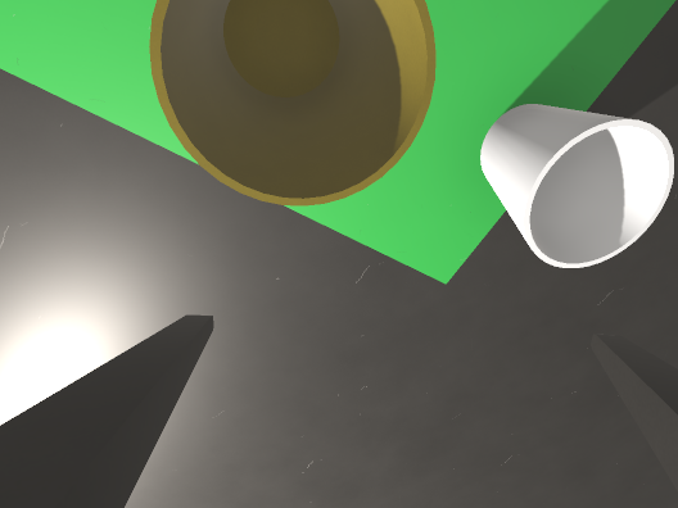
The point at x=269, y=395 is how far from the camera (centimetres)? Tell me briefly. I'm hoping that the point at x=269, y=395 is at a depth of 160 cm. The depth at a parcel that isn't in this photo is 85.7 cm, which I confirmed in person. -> About 36.2 cm.
